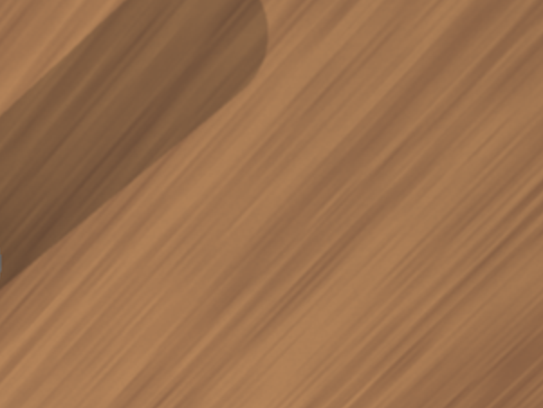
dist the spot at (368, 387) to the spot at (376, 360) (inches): 0.2
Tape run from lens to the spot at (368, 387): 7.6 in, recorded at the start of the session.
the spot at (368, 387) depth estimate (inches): 7.6
